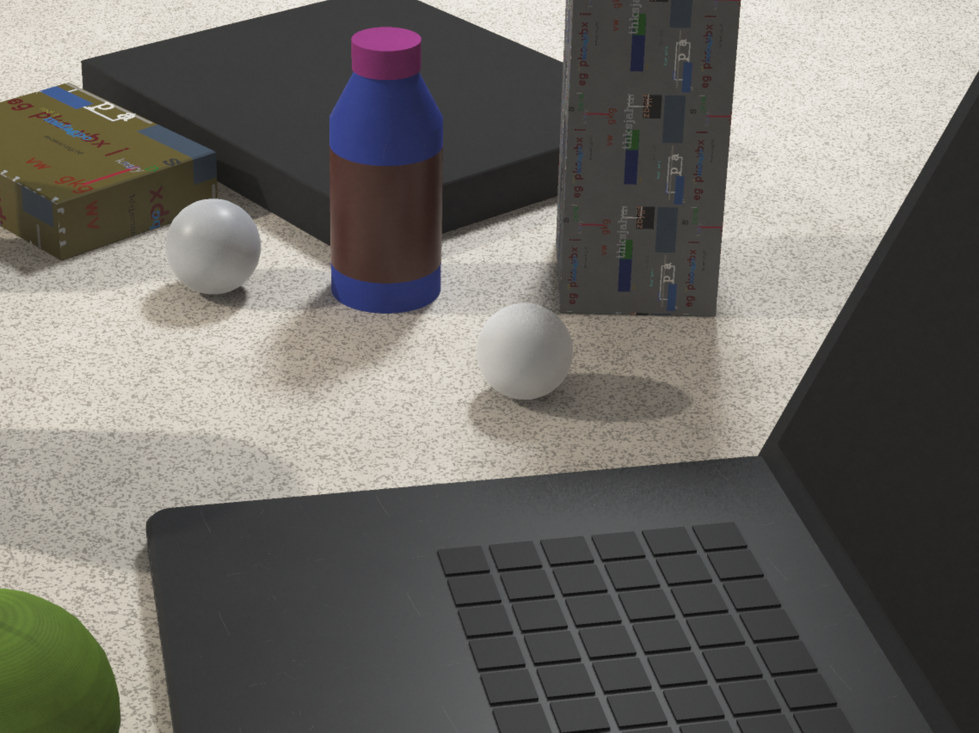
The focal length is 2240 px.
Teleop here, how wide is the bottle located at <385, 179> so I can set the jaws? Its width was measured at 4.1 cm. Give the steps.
Actual span = 4.1 cm (from the question)
Answer: 4.1 cm
